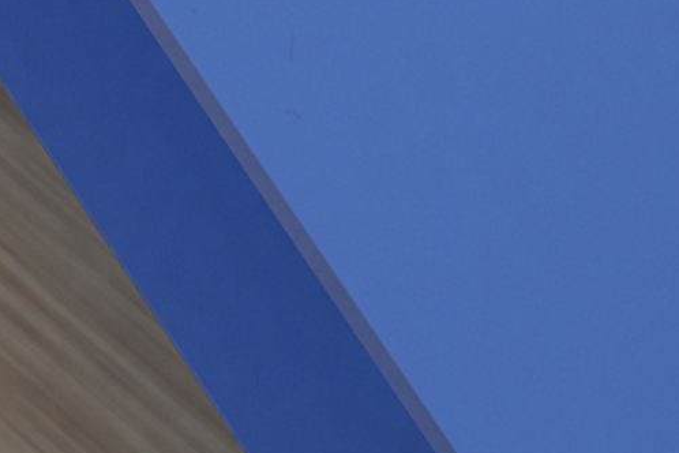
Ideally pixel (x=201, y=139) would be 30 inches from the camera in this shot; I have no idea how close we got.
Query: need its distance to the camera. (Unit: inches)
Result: 21.8 inches
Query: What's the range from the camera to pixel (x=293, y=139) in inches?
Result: 11 inches
